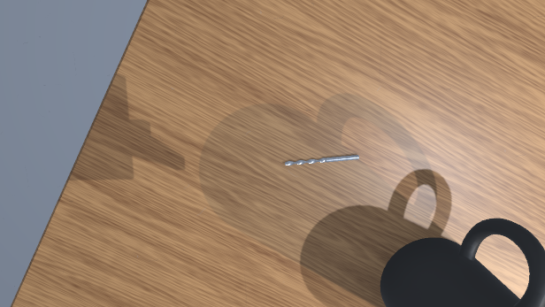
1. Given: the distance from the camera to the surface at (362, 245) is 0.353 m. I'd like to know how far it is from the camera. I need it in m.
0.353 m.
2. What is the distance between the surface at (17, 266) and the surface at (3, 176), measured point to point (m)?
0.321 m.
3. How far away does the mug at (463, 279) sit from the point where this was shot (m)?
0.284 m.
